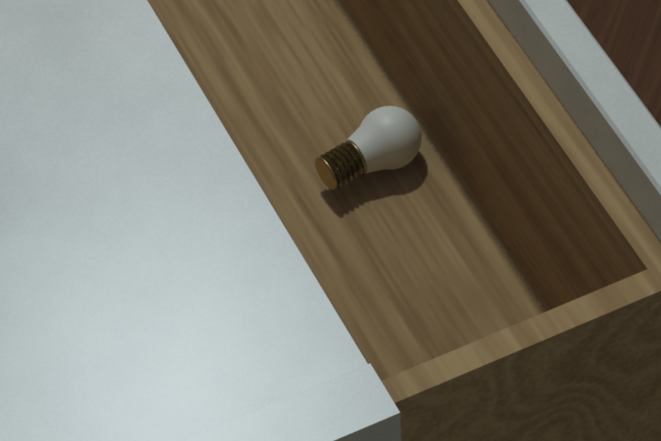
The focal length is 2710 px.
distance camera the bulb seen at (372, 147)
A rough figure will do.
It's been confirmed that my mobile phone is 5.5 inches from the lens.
Looks like 33 inches.

